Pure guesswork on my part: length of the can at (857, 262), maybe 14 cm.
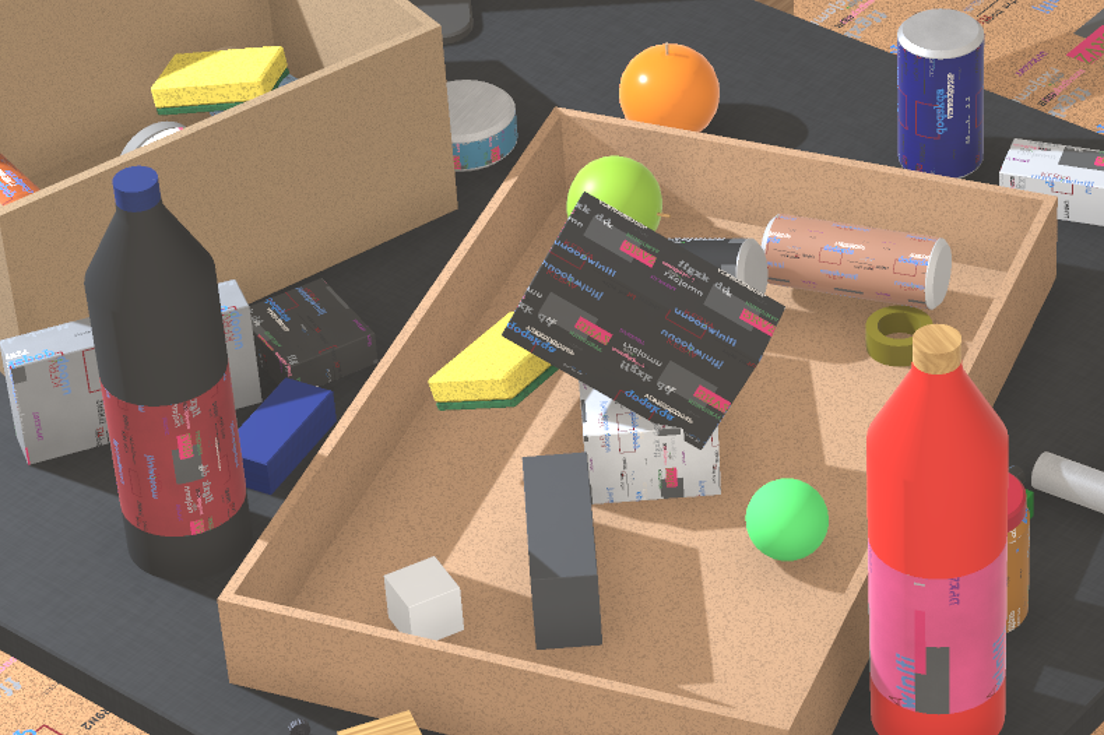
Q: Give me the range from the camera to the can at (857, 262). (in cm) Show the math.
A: Physical size ~ 13.9 cm
Edge pixels: (762, 247), (949, 275)
Size in pixels = sqrt((949 - 762)**2 + (275 - 247)**2) = 189 px
Focal length ~ 3990 px
Distance = focal length * physical size / size in pixels = 3990 * 13.9 / 189 = 293.4 cm
